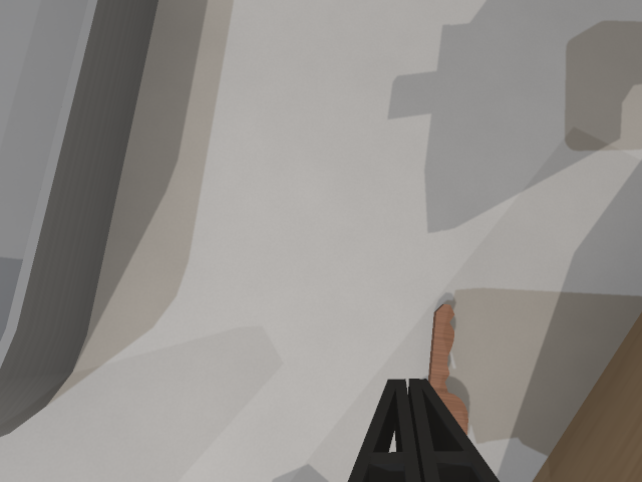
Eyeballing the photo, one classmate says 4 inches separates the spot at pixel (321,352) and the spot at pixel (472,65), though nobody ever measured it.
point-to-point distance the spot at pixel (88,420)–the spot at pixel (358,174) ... 4 inches
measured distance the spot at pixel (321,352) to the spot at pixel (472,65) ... 5 inches
